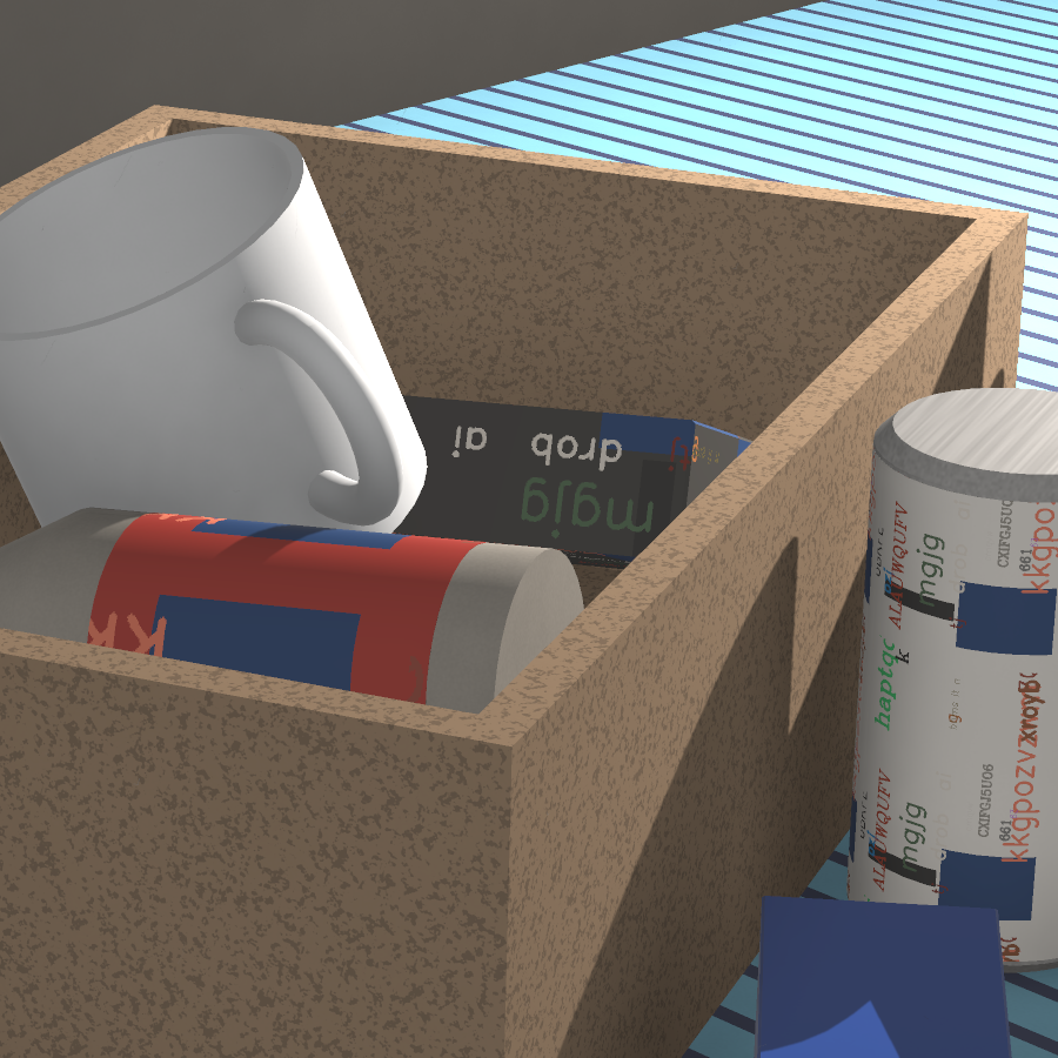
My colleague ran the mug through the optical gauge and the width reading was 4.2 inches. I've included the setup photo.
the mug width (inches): 4.2
